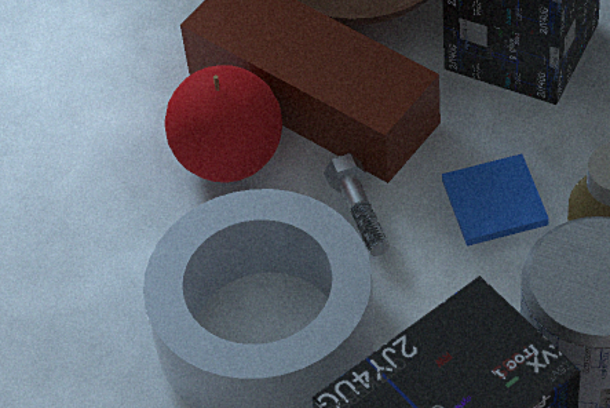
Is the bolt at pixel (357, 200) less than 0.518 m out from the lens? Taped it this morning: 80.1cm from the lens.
no
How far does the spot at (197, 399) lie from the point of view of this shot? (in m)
It's 0.753 m away.
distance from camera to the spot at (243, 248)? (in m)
0.782 m.
